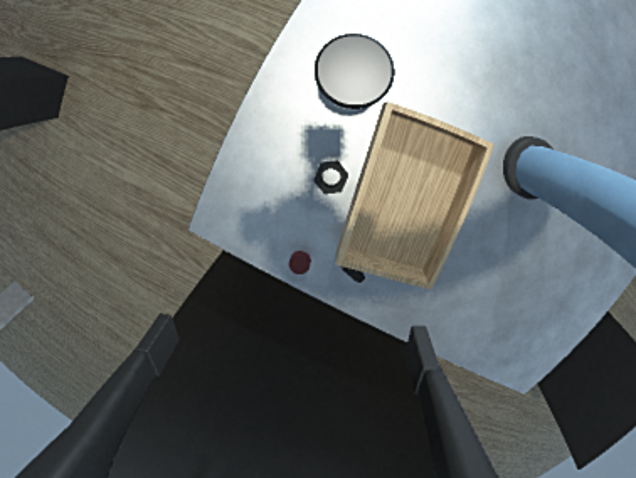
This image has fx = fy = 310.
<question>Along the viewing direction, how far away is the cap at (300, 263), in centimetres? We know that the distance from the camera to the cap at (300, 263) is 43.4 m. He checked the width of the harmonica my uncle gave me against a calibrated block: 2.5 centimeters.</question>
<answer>Roughly 43.4 centimeters. The 43.4 m figure must have the wrong number or unit.</answer>
